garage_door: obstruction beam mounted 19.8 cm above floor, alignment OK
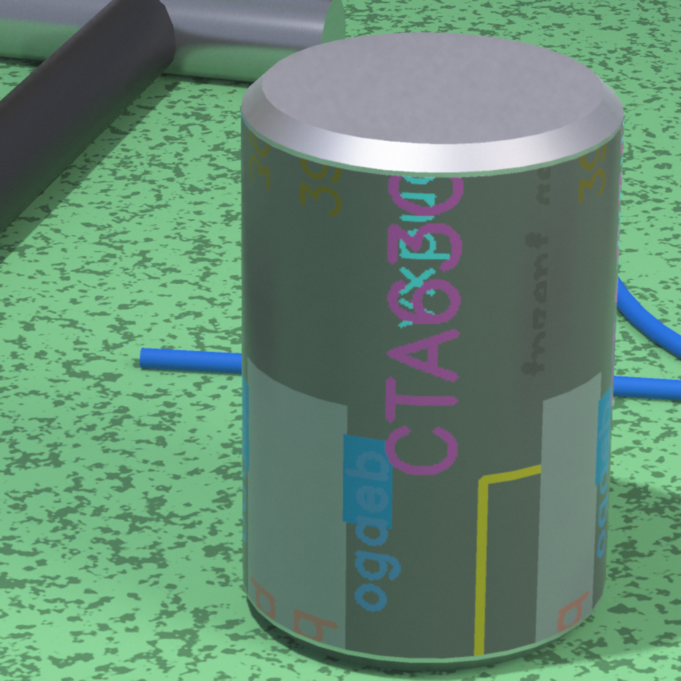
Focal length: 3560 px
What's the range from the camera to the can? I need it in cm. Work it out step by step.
Actual size ~ 7.3 cm
Opposite edges: (242, 351), (614, 351)
Size in the image = 614 - 242 = 372 px
Depth = focal length * actual size / size in the image = 3560 * 7.3 / 372 = 69.9 cm
